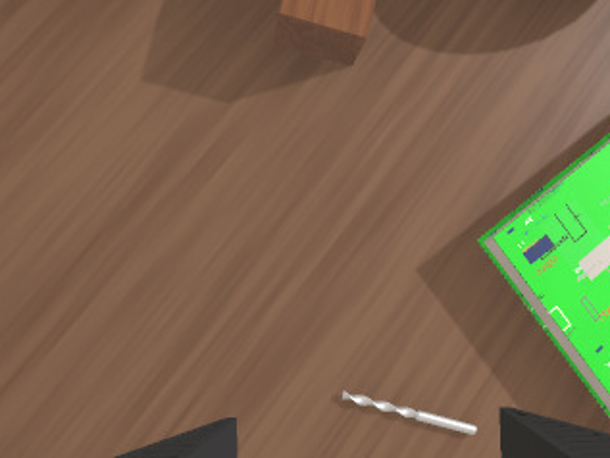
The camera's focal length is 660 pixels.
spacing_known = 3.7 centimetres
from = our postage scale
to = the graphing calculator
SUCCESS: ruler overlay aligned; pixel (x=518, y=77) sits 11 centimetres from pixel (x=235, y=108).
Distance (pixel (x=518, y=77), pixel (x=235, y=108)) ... 11 centimetres
